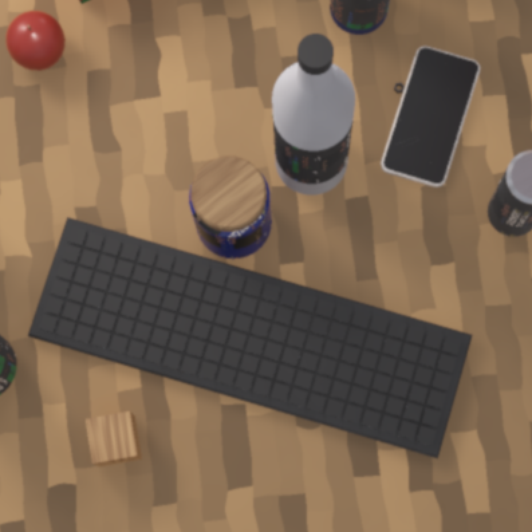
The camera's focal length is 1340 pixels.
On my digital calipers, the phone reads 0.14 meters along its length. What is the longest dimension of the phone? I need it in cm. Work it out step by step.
Actual span = 14.0 cm, as given
There's nothing to calculate: the length is 14.0 cm.
